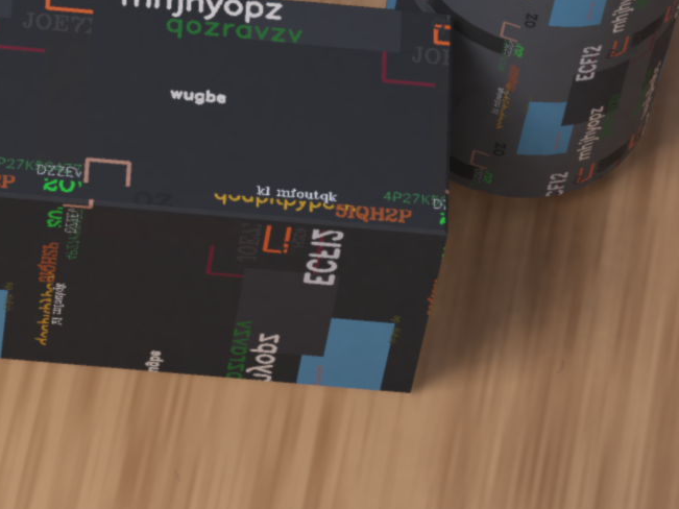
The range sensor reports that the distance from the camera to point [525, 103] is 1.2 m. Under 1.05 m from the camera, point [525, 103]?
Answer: no
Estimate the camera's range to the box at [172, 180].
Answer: The camera is 1.15 m from the box at [172, 180].
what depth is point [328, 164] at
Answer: It's 1.16 m away.
